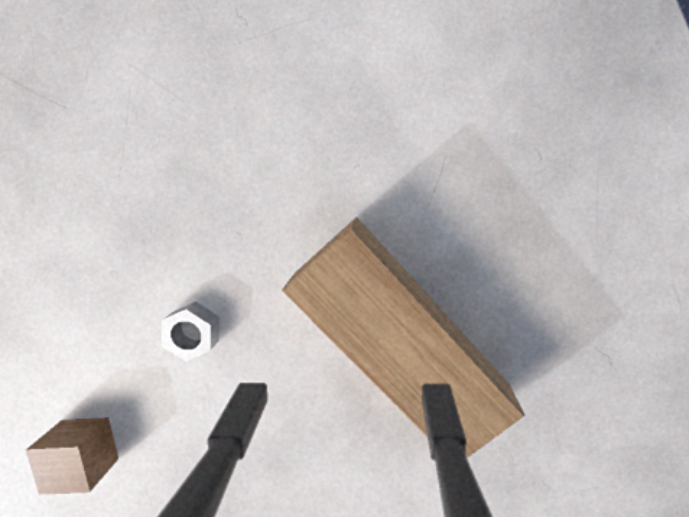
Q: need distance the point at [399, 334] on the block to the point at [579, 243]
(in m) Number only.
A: 0.136
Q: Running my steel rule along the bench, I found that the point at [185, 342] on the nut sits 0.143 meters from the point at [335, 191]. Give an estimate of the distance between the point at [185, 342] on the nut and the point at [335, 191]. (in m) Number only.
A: 0.143
